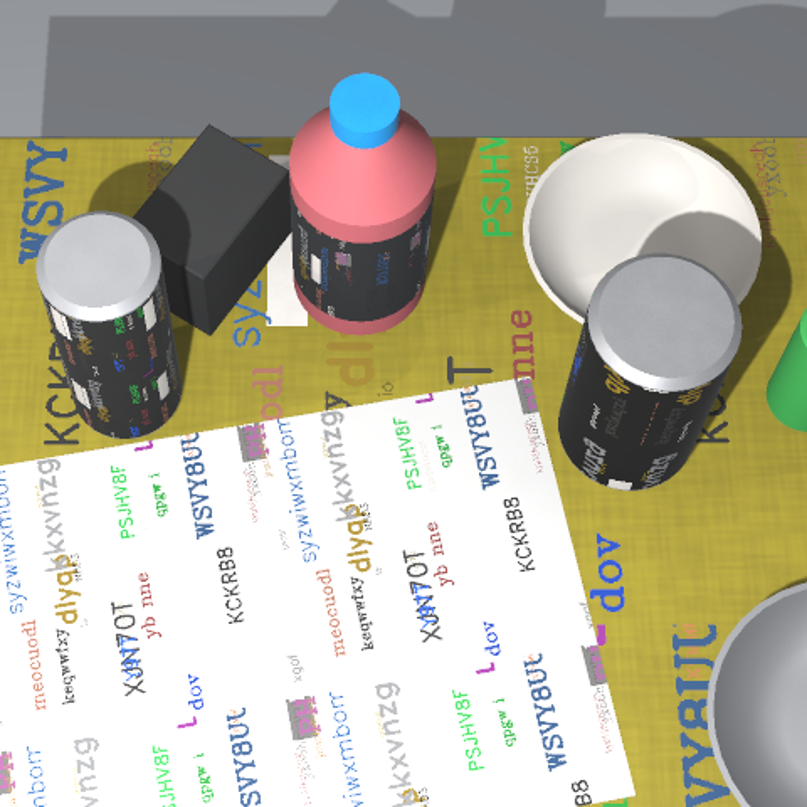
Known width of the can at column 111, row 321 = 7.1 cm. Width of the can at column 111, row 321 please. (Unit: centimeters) 7.1
